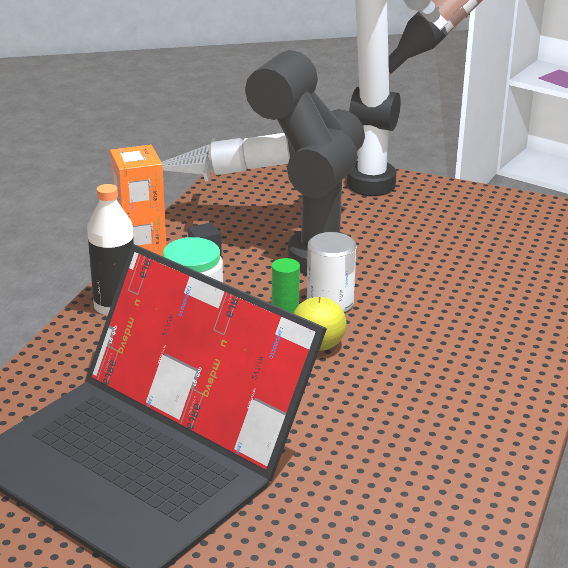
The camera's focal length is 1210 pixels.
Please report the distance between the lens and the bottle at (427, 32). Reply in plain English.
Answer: It's 2.43m away.
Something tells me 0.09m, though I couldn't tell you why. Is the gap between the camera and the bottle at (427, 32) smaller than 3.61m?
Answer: yes
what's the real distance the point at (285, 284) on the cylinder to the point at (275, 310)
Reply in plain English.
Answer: Around 0.29m, point to point.
